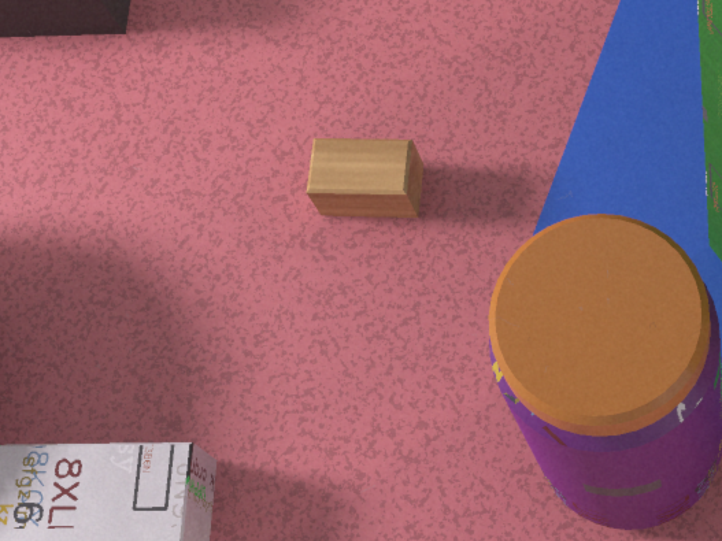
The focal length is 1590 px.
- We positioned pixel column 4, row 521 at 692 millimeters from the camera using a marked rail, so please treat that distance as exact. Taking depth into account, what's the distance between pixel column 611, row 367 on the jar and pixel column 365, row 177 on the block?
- 230 millimeters
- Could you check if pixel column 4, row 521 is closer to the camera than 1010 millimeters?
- Yep
